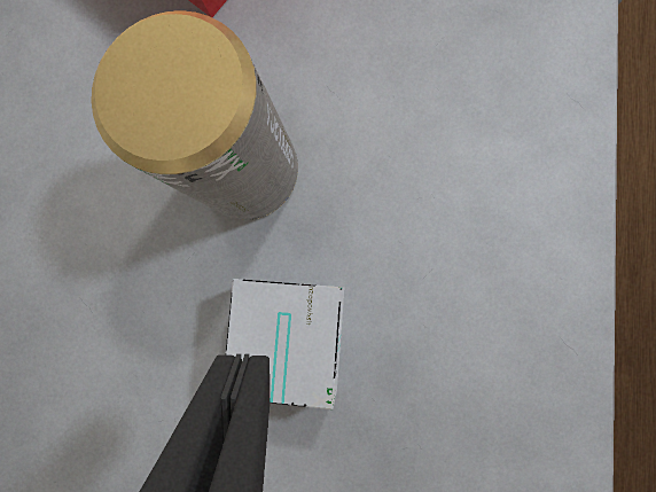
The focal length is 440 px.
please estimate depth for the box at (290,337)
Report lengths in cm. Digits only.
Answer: 23.1
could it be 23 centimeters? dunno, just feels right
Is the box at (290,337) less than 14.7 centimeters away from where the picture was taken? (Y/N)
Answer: N
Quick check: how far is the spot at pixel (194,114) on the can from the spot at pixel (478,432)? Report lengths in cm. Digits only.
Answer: 23.2
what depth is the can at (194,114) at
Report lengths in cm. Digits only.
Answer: 16.3
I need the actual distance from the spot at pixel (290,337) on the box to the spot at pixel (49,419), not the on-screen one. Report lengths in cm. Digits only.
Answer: 17.8
